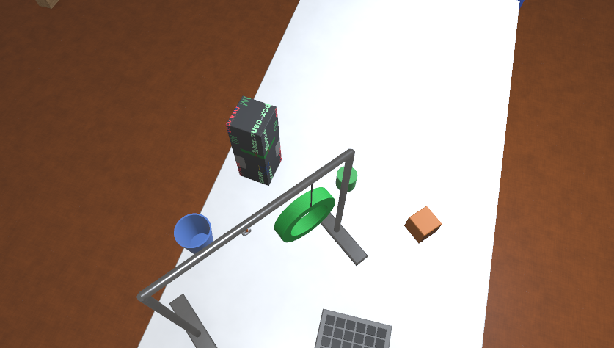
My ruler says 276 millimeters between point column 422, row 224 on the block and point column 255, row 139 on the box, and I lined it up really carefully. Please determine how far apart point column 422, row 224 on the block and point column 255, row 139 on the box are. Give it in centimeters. 27.6 cm
